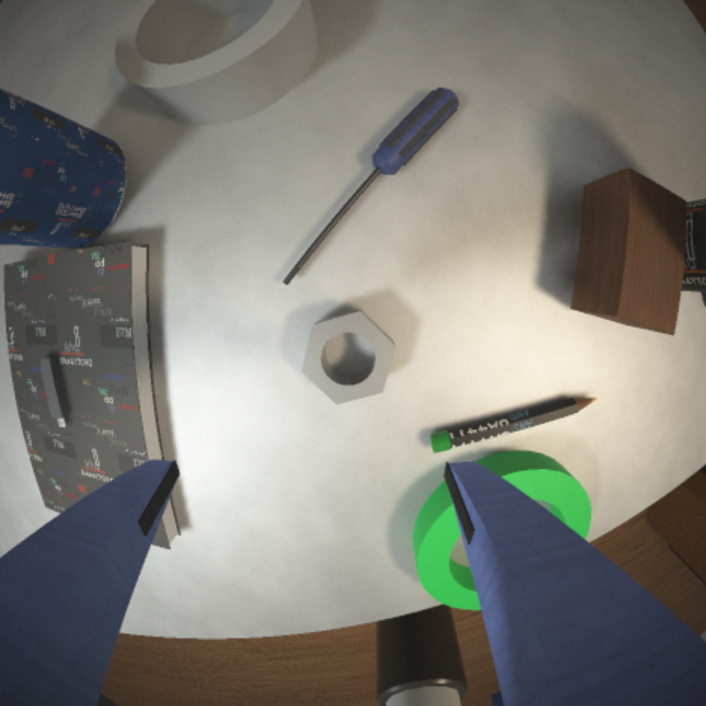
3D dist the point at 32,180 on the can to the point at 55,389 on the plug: 129 mm
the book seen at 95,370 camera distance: 168 mm
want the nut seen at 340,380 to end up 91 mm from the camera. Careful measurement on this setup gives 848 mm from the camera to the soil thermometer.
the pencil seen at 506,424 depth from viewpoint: 172 mm
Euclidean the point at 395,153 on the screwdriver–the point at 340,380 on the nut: 111 mm
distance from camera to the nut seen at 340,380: 166 mm
